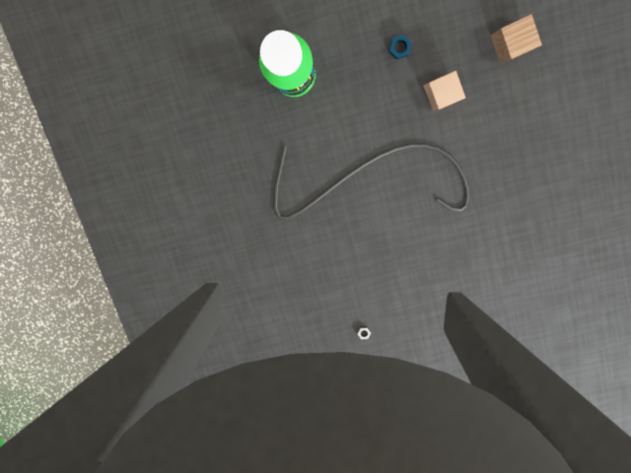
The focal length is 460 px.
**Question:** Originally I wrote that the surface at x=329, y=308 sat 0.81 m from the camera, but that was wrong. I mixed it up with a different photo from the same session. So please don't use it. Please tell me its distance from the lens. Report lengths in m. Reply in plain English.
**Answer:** Maybe 0.519 m.

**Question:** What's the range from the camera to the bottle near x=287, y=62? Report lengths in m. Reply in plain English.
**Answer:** It's roughly 0.339 m from the lens.

